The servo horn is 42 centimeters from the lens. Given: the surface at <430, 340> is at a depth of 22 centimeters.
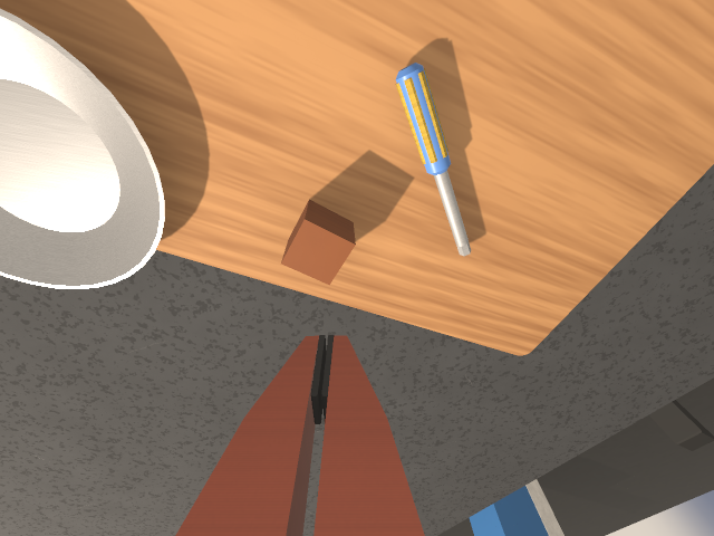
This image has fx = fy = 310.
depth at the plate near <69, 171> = 14 centimeters.
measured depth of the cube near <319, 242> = 14 centimeters.
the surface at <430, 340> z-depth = 22 centimeters.
